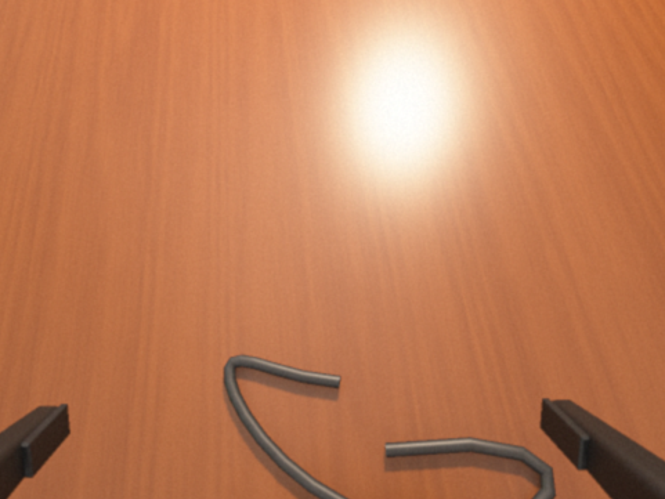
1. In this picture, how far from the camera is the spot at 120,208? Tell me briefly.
The spot at 120,208 sits about 28.1 cm away.
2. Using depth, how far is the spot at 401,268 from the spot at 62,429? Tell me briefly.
Somewhere around 17.6 cm.
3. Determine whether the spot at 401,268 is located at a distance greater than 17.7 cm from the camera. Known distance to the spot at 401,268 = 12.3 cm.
No
